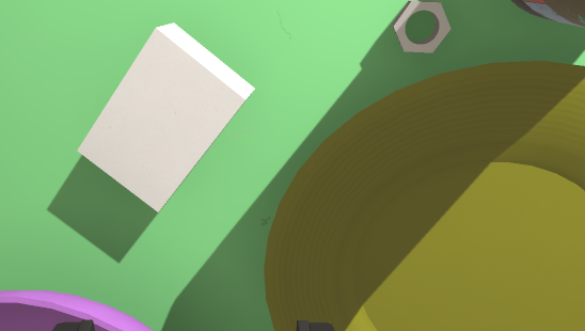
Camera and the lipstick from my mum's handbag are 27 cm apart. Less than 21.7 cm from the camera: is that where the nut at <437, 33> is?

Yep

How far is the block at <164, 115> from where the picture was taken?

18.4 cm

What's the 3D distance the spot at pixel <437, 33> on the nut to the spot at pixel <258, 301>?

13.4 cm

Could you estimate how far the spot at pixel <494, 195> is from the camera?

19.9 cm

